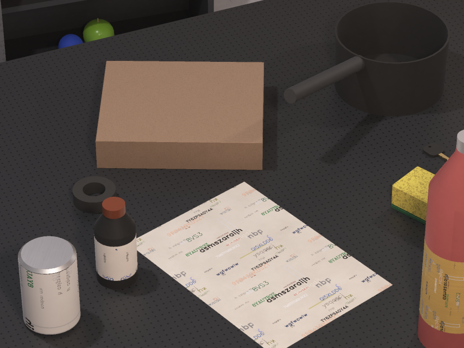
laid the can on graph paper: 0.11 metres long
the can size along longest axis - 0.11 metres
